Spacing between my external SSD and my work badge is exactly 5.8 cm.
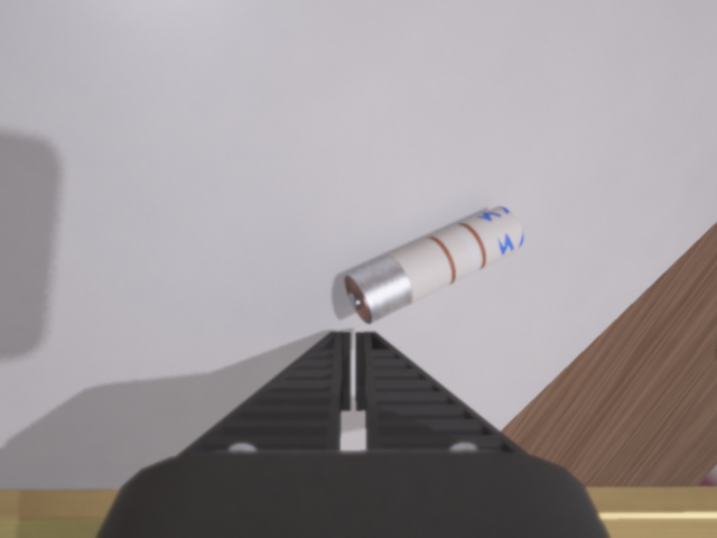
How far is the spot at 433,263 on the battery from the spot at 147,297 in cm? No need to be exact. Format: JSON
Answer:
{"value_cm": 7}
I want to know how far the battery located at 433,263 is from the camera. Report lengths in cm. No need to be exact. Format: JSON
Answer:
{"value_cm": 12}
